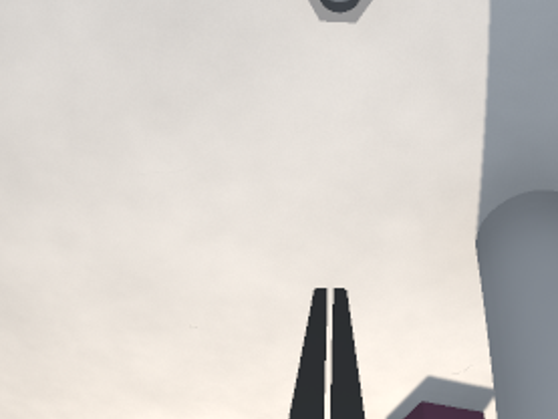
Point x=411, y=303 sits 264mm from the camera.
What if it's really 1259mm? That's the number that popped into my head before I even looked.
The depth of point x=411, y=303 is 264mm.
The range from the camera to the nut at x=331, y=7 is 170mm.
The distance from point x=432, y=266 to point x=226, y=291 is 95mm.
